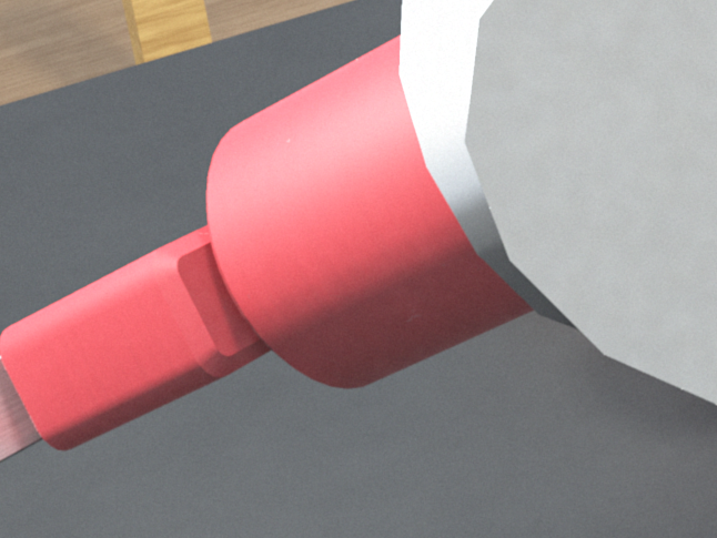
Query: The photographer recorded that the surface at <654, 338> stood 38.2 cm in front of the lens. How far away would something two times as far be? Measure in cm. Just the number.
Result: 76.4
